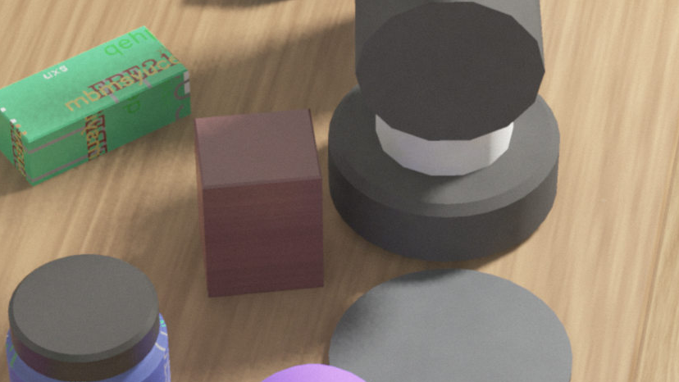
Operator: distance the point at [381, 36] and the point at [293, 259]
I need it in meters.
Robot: 0.114 m
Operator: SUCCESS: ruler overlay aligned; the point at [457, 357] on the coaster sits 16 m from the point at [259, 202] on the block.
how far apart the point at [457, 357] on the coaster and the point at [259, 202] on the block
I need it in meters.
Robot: It looks closer to 0.105 m, so I'd double-check that 16 m.
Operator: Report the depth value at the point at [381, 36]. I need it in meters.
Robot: 1.169 m
